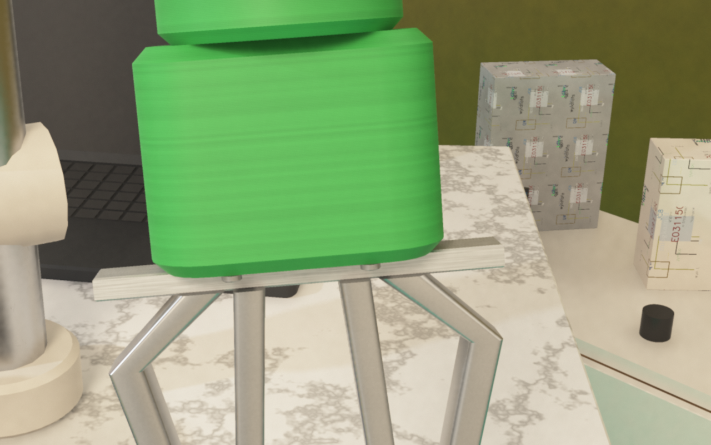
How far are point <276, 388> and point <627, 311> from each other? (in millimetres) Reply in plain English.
Estimated: 696 millimeters.

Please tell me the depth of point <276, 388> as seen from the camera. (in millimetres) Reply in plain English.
The depth is 707 millimeters.

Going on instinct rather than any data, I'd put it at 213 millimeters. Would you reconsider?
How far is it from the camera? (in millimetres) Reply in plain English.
I'd say 707 millimeters.

